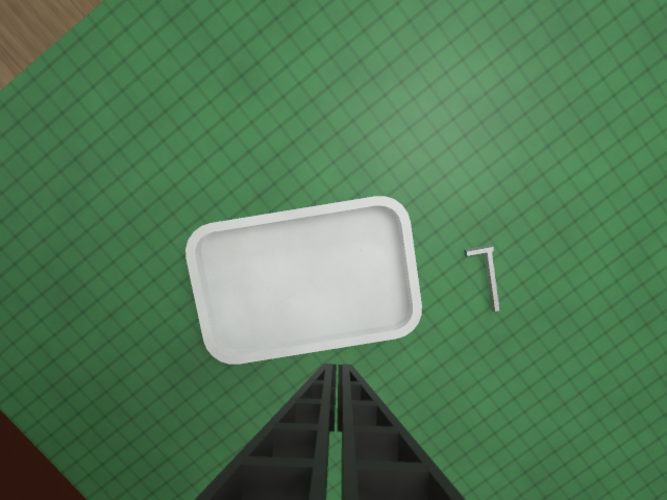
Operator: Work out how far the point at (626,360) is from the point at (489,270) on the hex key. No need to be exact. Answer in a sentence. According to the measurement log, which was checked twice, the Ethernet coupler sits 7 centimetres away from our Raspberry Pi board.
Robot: Measured point to point, the point at (489,270) on the hex key and the point at (626,360) are 16 centimetres apart.
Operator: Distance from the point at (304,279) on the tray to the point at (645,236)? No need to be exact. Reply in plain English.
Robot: Straight-line distance, the point at (304,279) on the tray to the point at (645,236): 31 centimetres.
